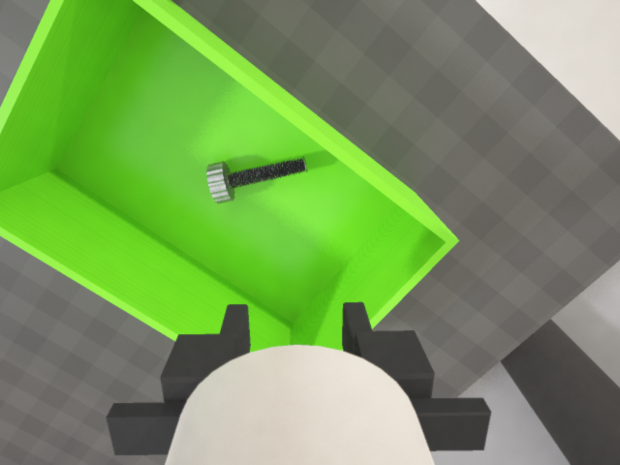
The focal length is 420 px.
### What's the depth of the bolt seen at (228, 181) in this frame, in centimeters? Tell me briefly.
About 24 cm from the camera.

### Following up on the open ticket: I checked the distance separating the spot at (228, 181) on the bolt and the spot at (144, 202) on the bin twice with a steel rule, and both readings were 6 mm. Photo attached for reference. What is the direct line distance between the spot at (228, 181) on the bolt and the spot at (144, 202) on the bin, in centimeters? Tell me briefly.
I think there's been a mix-up: it looks like 6 cm, not 6 mm.

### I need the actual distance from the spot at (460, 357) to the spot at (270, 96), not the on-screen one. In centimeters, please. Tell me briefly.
Somewhere around 24 cm.

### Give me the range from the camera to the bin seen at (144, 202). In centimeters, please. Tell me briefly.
It's 26 cm away.

